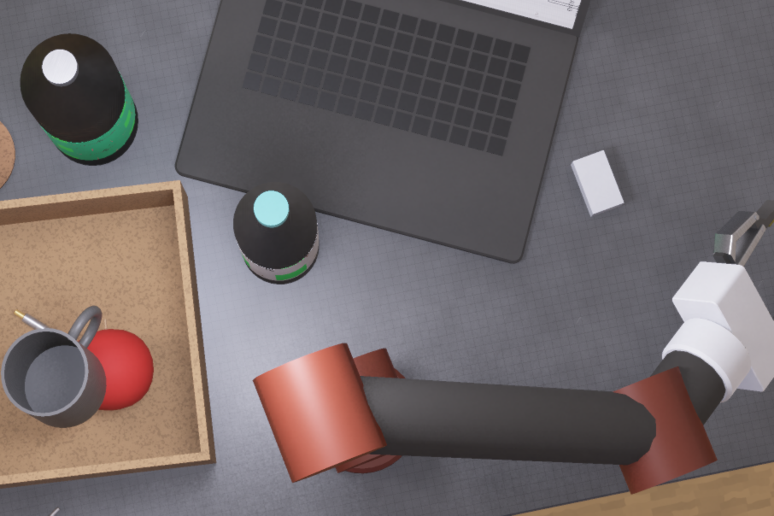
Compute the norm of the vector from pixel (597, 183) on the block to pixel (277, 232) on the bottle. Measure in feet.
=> The Euclidean distance from pixel (597, 183) on the block to pixel (277, 232) on the bottle measures 1.3 ft.
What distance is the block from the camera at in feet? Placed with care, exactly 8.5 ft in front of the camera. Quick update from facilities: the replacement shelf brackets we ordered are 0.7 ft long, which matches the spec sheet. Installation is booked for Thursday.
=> The range from the camera to the block is 8.5 ft.
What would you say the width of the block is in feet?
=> The span of the block from edge to edge is 0.1 ft.
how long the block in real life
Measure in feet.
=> The true length of the block, not its pixel size, is 0.2 ft.
